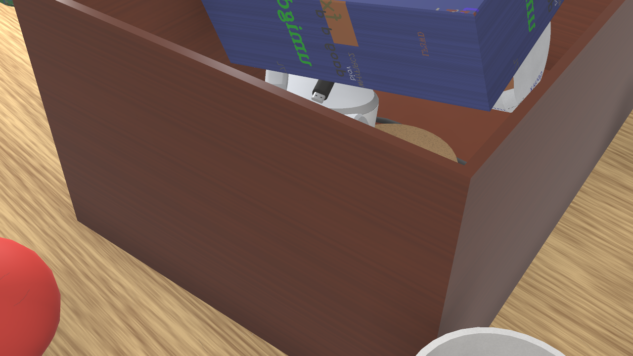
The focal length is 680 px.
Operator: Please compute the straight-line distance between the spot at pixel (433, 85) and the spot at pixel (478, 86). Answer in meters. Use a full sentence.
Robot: A string stretched from the spot at pixel (433, 85) to the spot at pixel (478, 86) would measure 0.028 m.
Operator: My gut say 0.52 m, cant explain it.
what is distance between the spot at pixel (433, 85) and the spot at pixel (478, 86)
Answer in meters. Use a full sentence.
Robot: A string stretched from the spot at pixel (433, 85) to the spot at pixel (478, 86) would measure 0.028 m.
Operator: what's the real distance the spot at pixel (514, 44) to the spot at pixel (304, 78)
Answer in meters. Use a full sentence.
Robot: The vector from the spot at pixel (514, 44) to the spot at pixel (304, 78) has a length of 0.179 m.
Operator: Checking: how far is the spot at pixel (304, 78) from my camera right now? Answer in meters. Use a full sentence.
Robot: Measured from the camera, the spot at pixel (304, 78) is 0.5 m away.
